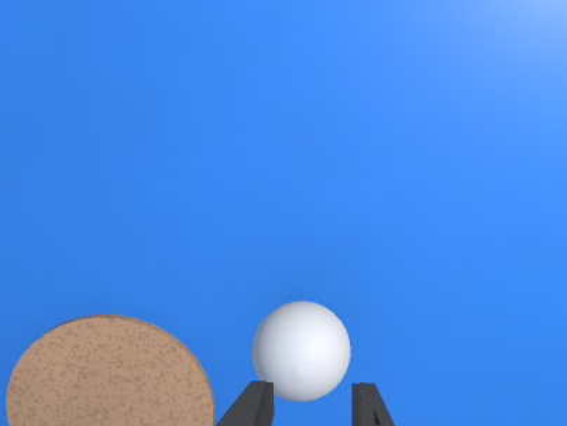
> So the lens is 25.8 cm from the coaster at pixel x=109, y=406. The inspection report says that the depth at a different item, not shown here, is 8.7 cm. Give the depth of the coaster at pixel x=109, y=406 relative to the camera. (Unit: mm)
258 millimetres.
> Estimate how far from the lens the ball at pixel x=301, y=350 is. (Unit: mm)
211 millimetres.
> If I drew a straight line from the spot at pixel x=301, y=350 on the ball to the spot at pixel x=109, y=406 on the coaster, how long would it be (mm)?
102 millimetres.
